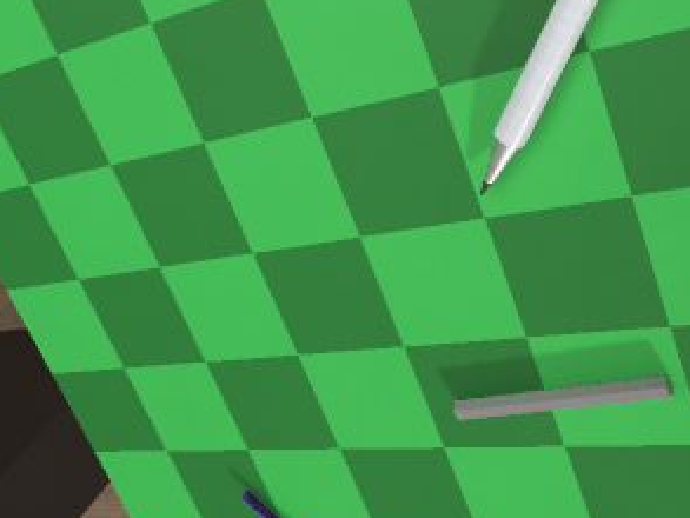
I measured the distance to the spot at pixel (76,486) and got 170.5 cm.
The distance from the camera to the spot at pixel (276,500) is 45.7 cm.
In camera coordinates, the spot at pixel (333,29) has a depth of 32.5 cm.
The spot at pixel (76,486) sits 170.5 cm from the camera.
